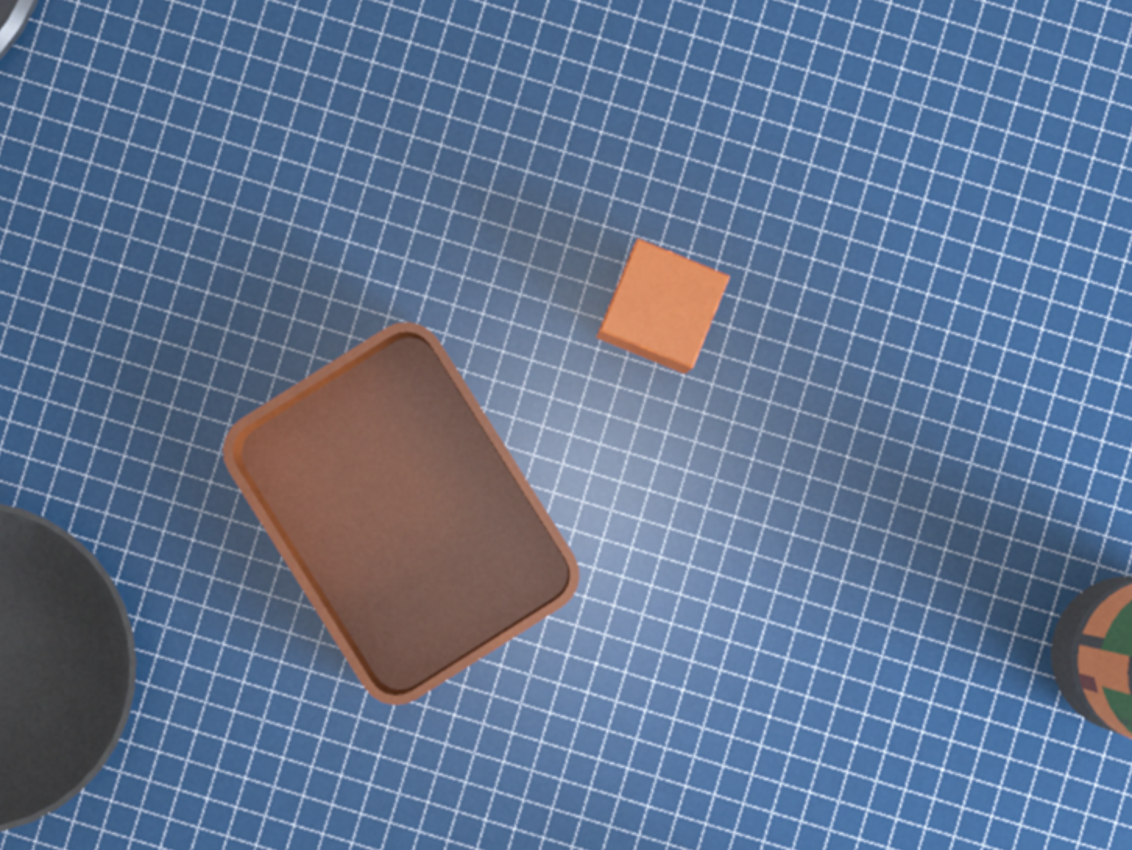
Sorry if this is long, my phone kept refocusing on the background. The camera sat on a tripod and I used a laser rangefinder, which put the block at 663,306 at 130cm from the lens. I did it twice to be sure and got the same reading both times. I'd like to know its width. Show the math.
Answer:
Depth = 130.0 cm (your figure)
Edges: (616, 287), (708, 325)
Span in pixels = sqrt((708 - 616)^2 + (325 - 287)^2) = 100 px
Focal length ≈ 2290 px
Real span = depth * span in pixels / focal length = 130.0 * 100 / 2290 = 5.7 cm
